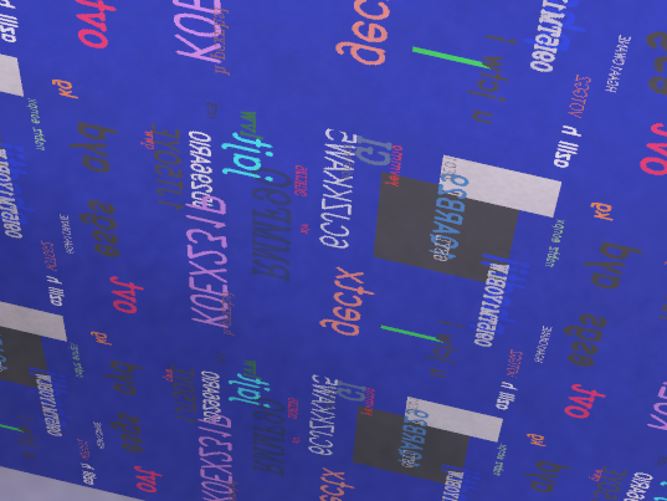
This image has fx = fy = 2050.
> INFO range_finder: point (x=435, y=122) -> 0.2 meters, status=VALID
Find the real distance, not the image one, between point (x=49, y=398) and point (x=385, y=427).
0.05 meters
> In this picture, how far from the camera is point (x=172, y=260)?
0.24 meters
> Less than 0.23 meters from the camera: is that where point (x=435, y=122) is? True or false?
true
